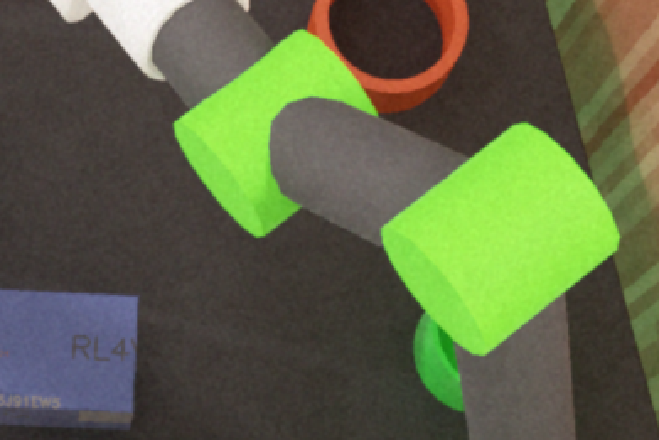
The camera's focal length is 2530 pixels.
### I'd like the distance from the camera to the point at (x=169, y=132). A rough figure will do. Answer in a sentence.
The z-distance from the camera to the point at (x=169, y=132) is 152 centimeters.

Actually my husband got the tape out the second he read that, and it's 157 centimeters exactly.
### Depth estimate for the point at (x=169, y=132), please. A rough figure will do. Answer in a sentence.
Relative to the camera, the point at (x=169, y=132) sits at a depth of 157 centimeters.

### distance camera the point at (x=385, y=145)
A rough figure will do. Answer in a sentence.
The point at (x=385, y=145) is at a depth of 107 centimeters.

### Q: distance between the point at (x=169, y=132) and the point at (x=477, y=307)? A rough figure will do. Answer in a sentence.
The vector from the point at (x=169, y=132) to the point at (x=477, y=307) has a length of 60 centimeters.

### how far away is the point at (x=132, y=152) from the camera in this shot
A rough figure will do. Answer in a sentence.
The point at (x=132, y=152) sits 156 centimeters from the camera.

